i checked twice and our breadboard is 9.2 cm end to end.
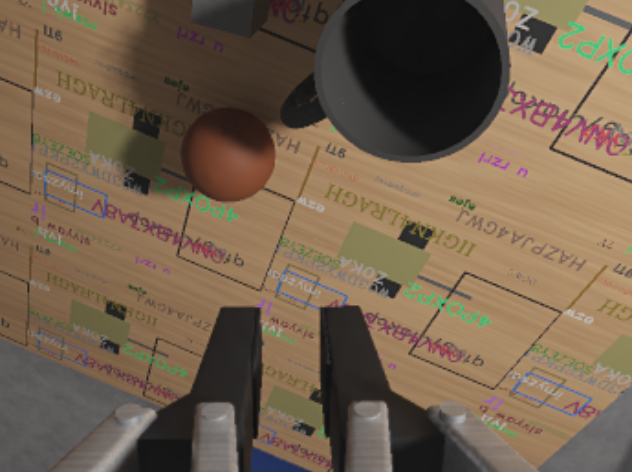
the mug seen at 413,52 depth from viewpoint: 31.7 cm
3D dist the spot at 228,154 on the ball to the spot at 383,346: 21.1 cm
